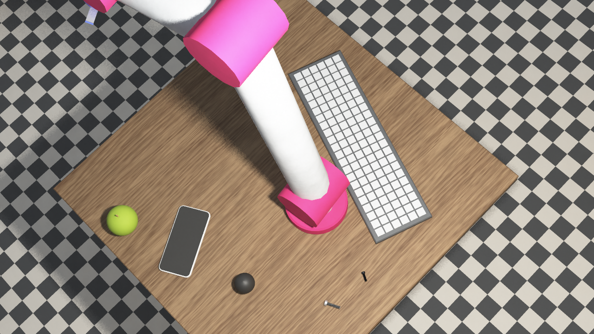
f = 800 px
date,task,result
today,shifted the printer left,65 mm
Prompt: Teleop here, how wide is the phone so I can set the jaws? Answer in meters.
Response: 0.07 m

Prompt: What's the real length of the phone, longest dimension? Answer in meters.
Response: 0.15 m

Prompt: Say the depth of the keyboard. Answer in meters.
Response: 1.71 m

